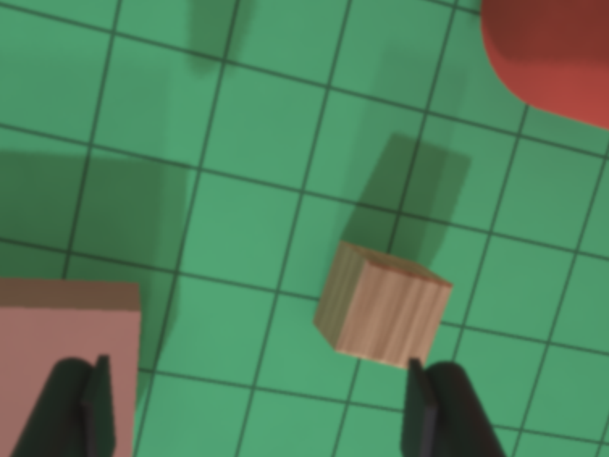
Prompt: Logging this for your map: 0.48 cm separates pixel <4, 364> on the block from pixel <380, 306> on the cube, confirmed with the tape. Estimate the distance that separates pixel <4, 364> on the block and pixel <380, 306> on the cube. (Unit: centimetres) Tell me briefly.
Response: It looks closer to 10.2 cm, so I'd double-check that 0.48 cm.

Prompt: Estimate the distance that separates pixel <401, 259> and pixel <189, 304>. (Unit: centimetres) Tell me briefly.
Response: Approximately 6.8 cm.

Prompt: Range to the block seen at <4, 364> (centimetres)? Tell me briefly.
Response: 18 cm.

